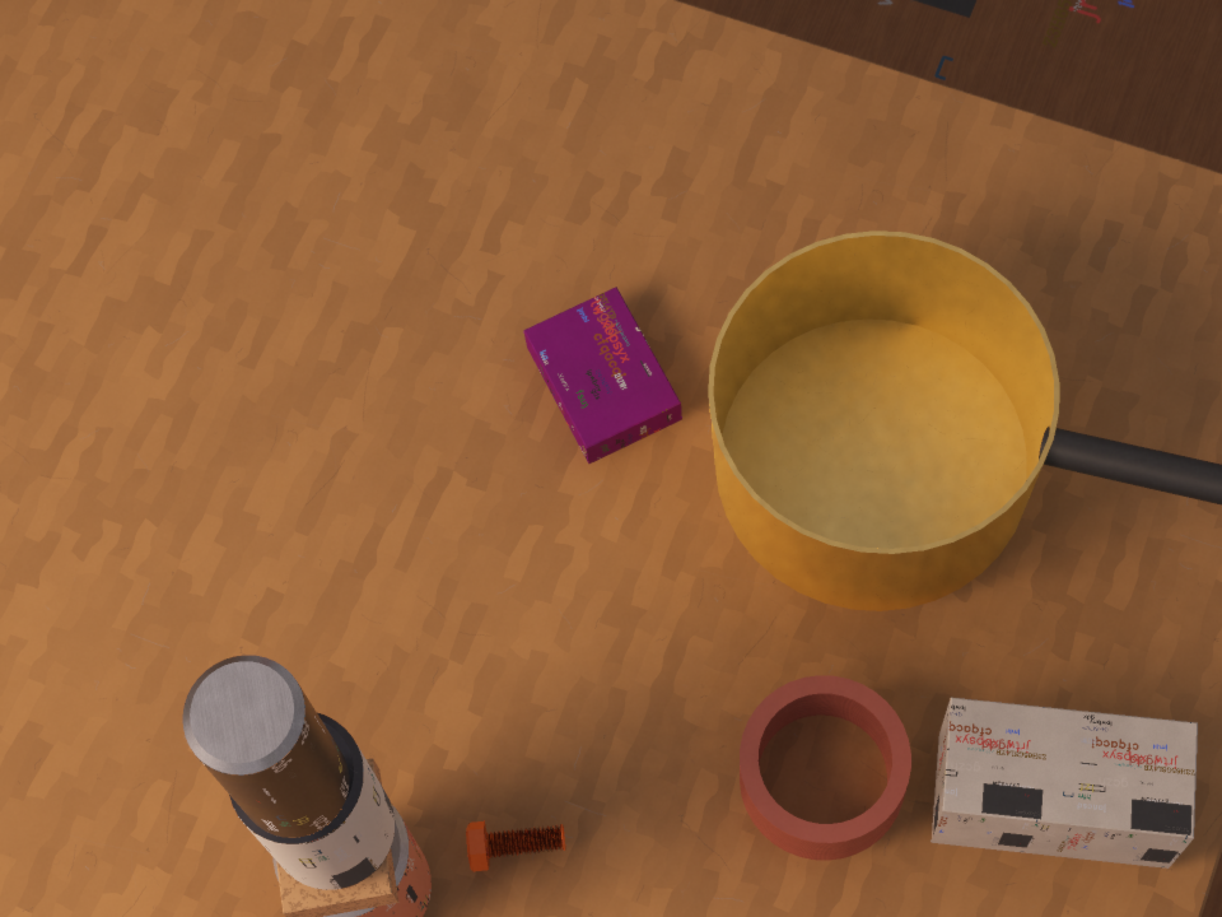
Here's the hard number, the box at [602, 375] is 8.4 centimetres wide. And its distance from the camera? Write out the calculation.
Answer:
Actual size = 8.4 cm (your figure)
Opposite edges: (556, 399), (651, 349)
Size in pixels = √((651 − 556)² + (399 − 349)²) = 107 px
Focal length ≈ 2380 px
Distance = focal length × actual size ÷ size in pixels = 2380 × 8.4 ÷ 107 = 186.8 cm
